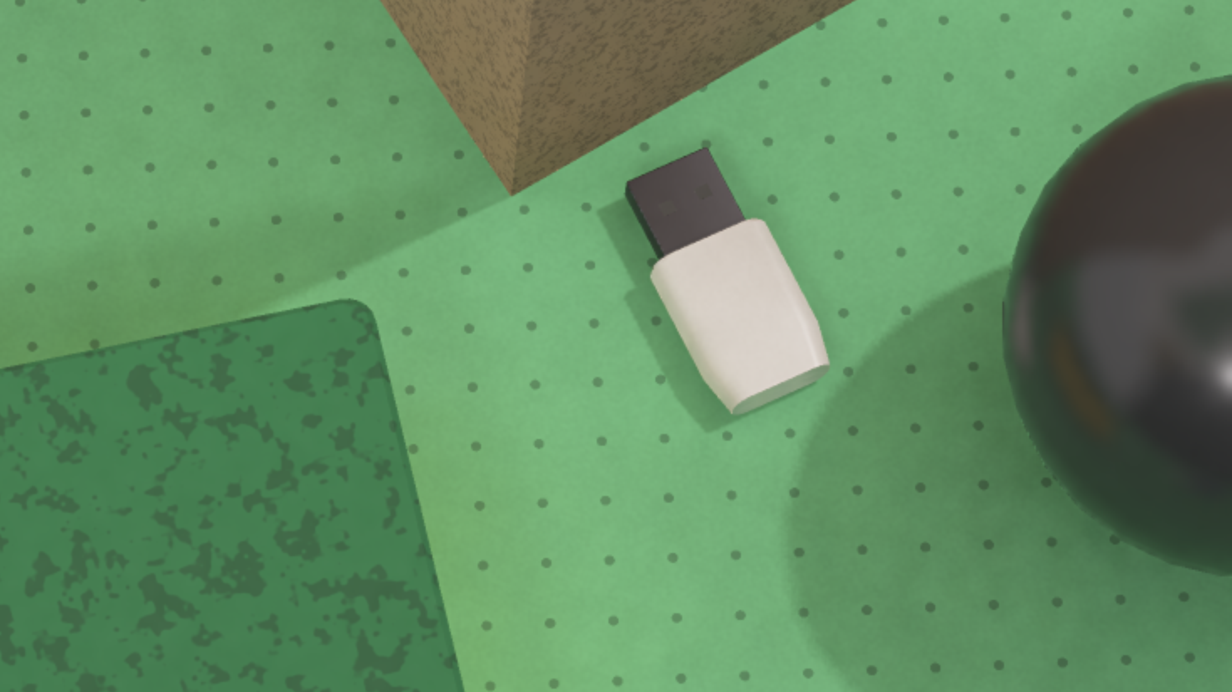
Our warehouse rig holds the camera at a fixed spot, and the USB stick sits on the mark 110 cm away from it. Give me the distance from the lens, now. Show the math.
Depth = 110.0 cm (from the question)
Answer: 110.0 cm
